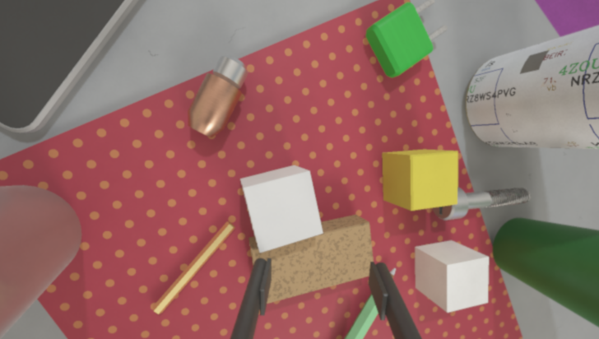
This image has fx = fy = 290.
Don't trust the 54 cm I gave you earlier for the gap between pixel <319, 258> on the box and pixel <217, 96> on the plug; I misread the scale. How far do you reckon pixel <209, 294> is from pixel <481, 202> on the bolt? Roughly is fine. 19 cm
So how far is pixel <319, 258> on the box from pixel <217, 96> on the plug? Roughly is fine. 11 cm
